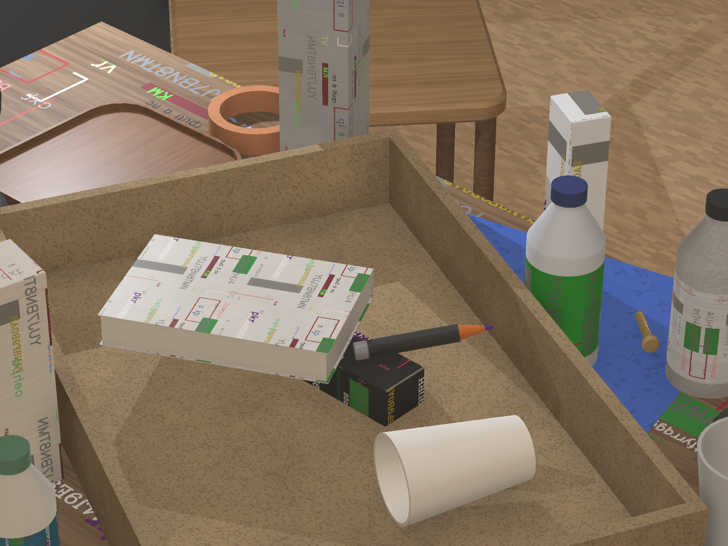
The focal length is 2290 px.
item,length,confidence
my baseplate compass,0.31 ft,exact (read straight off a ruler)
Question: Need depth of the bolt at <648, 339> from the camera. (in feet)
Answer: About 6.5 ft.

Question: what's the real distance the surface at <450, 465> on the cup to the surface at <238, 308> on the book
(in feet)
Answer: About 0.9 ft.

